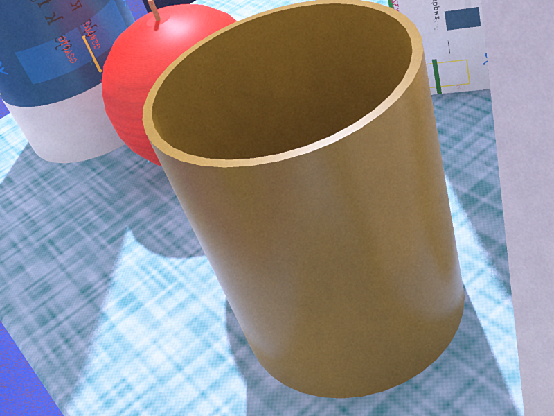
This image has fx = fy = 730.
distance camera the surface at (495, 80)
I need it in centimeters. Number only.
13.3
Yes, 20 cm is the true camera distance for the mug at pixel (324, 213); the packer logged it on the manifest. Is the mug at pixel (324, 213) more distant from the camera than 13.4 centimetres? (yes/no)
yes
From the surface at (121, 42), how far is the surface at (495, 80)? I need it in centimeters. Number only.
24.9
